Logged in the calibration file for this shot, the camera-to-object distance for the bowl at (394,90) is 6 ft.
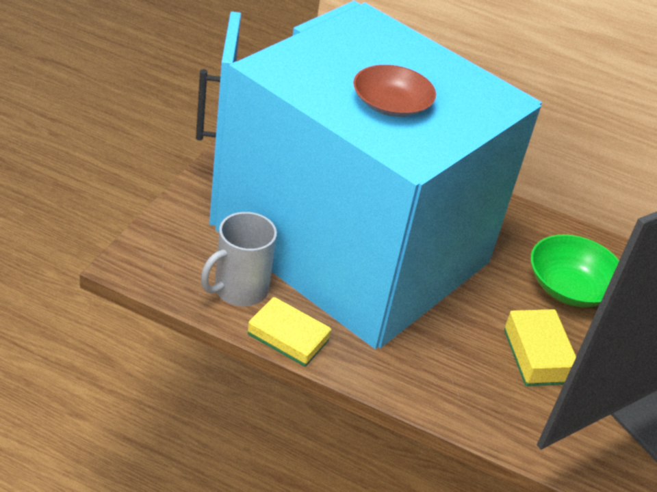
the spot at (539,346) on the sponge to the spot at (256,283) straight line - 2 ft
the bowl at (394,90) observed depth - 6 ft
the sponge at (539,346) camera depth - 6 ft
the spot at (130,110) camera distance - 12 ft
